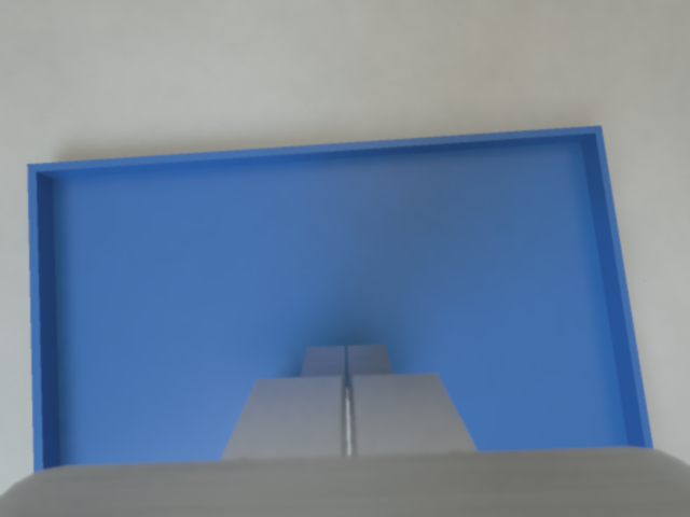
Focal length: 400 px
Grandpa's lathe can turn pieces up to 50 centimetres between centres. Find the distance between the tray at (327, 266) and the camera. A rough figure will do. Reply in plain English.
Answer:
The z-distance from the camera to the tray at (327, 266) is 18 centimetres.
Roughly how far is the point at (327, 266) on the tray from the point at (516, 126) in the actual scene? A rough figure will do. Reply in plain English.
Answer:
The Euclidean distance from the point at (327, 266) on the tray to the point at (516, 126) measures 12 centimetres.
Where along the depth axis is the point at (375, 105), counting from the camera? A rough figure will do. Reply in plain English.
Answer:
The point at (375, 105) has a depth from the camera of 20 centimetres.
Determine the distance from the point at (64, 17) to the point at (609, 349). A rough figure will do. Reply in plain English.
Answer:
The distance from the point at (64, 17) to the point at (609, 349) is 30 centimetres.
